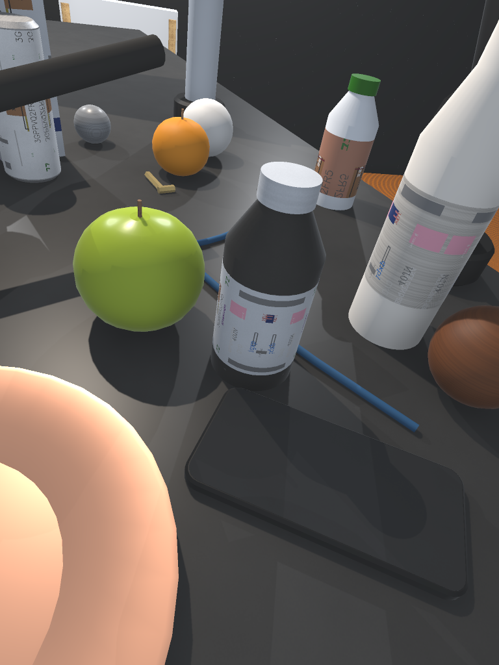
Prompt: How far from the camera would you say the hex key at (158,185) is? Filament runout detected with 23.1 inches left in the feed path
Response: 17.5 inches

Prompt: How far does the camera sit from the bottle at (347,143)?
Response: 17.1 inches

